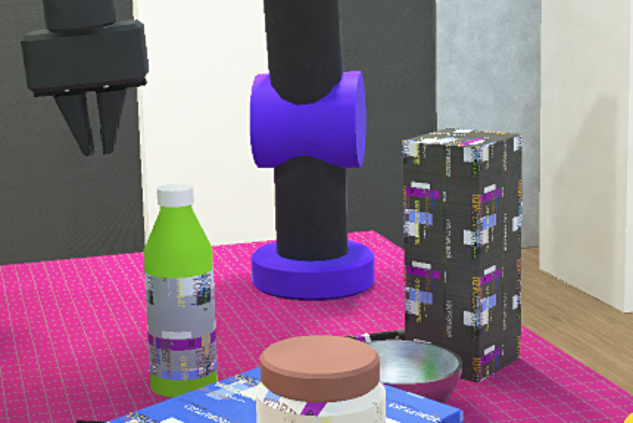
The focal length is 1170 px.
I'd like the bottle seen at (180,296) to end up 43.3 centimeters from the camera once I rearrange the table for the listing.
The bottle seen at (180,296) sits 93.5 centimeters from the camera.
